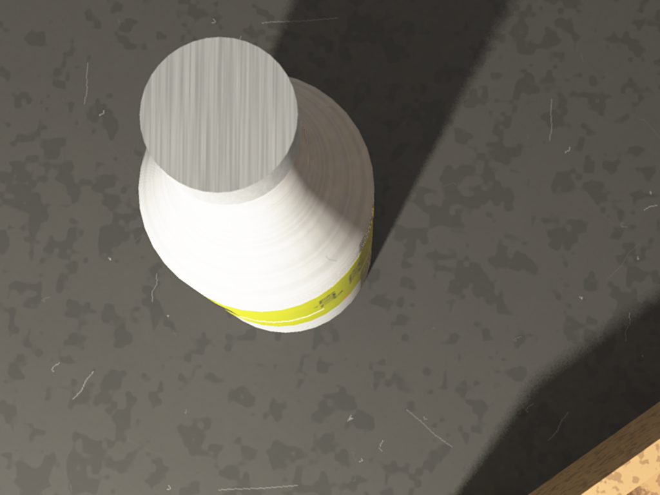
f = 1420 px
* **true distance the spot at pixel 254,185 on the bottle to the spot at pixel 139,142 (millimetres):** 242
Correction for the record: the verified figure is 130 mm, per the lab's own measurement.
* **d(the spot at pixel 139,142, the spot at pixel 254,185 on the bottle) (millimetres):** 130
